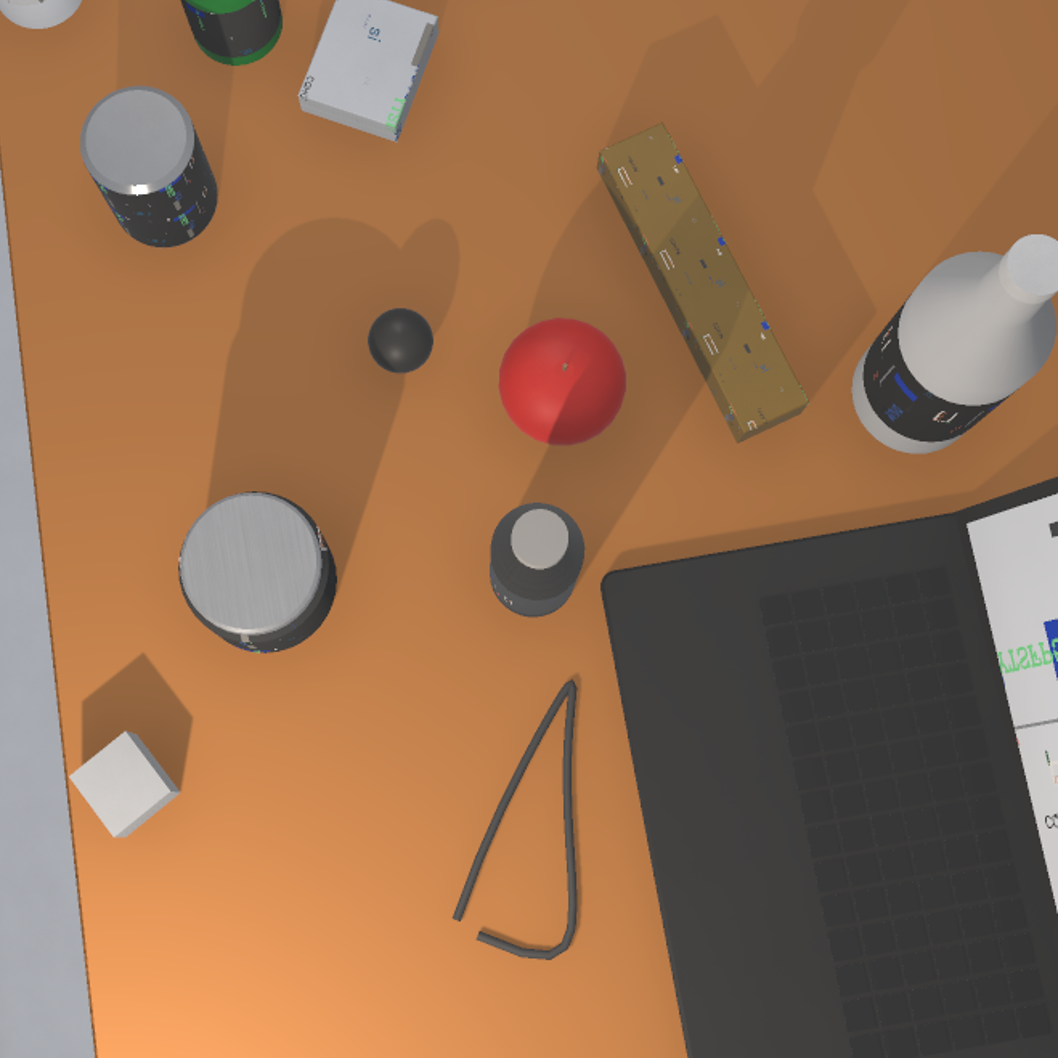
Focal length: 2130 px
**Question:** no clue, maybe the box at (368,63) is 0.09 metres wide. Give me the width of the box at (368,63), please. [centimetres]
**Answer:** 7 centimetres

